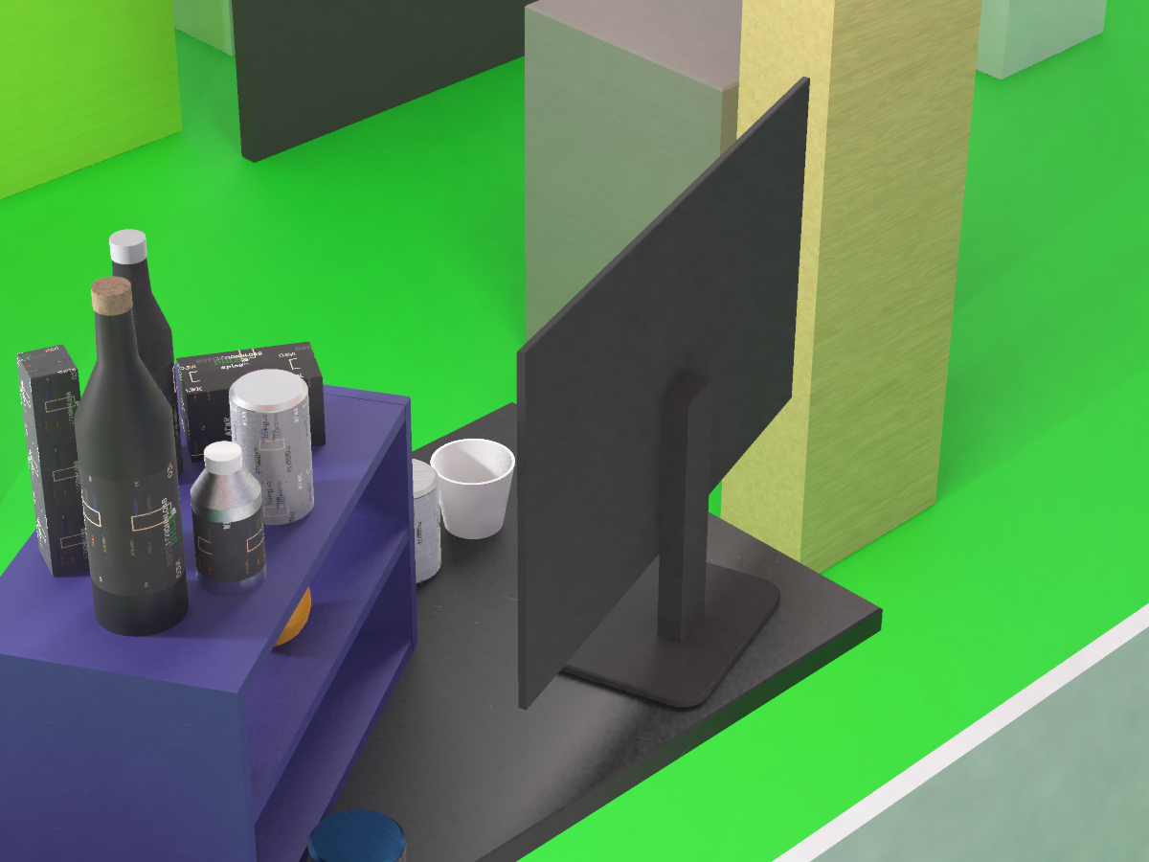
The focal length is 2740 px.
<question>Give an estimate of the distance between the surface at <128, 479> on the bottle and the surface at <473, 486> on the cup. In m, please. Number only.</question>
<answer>0.69</answer>
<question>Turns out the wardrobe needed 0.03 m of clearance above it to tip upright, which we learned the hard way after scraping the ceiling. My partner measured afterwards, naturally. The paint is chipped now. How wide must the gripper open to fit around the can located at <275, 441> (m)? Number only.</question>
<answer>0.06</answer>
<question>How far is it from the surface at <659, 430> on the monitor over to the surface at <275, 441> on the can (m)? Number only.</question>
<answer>0.41</answer>
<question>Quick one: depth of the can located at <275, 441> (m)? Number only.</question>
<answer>2.28</answer>
